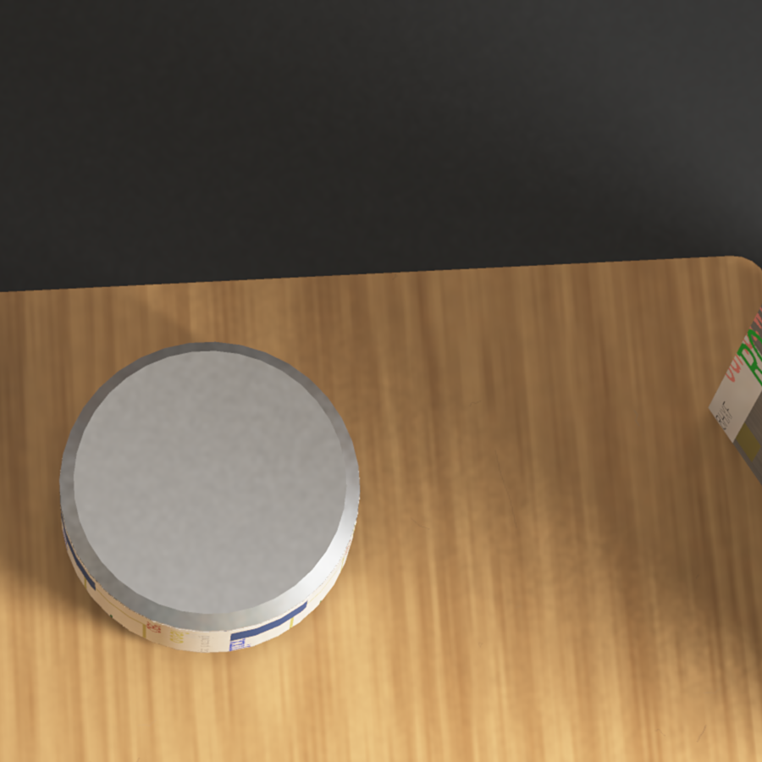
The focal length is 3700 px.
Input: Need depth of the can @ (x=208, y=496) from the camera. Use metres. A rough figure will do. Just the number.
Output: 1.04
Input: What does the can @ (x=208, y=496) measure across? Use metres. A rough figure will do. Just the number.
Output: 0.08
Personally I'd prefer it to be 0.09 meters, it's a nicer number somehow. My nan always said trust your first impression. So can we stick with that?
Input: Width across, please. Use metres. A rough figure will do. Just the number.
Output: 0.08
